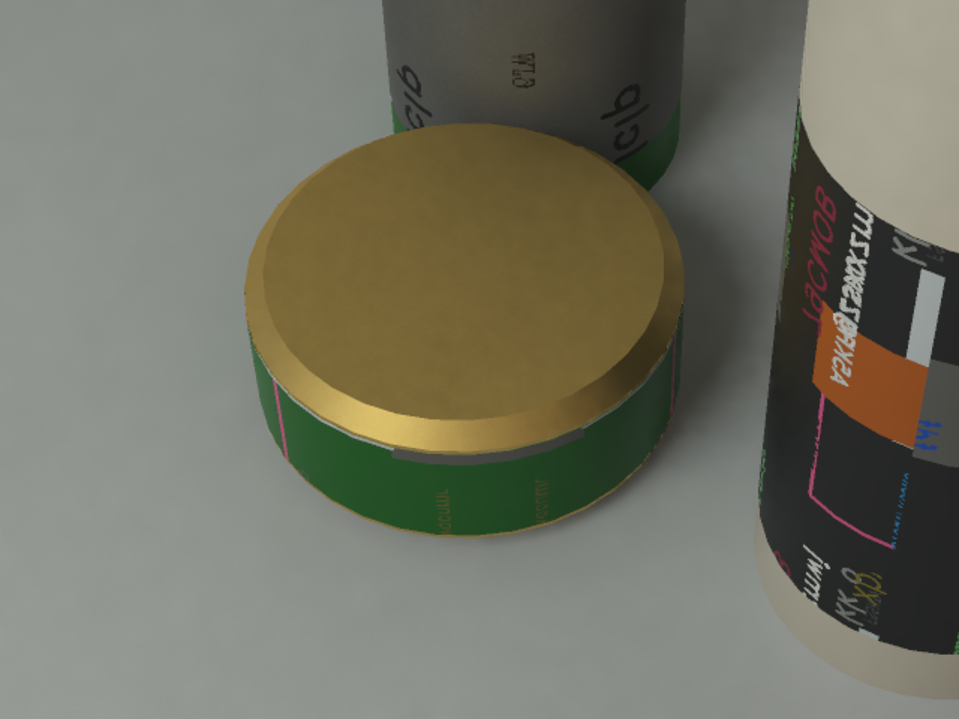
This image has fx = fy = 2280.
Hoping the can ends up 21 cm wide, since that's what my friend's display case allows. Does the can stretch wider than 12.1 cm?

No

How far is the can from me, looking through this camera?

~42.6 cm

